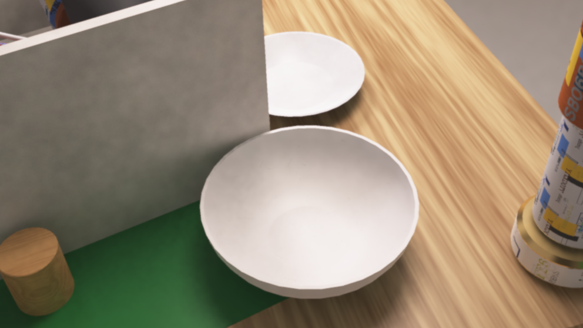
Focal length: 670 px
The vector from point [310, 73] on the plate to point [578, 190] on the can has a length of 0.36 m.
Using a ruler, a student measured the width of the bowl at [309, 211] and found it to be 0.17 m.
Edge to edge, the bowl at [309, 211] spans 0.17 m.
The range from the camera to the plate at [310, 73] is 0.73 m.
